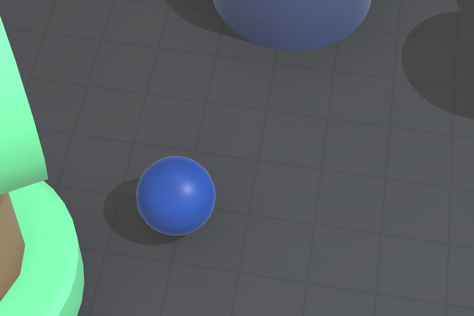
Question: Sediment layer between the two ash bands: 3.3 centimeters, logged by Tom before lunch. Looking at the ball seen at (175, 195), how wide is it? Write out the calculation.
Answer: Distance from the camera ≈ 48.0 cm
Edge pixels: (140, 213), (211, 178)
Apparent size = √((211 − 140)² + (213 − 178)²) = 79 px
Focal length ≈ 980 px
Actual size = distance from the camera × apparent size / focal length = 48.0 × 79 / 980 = 3.9 cm
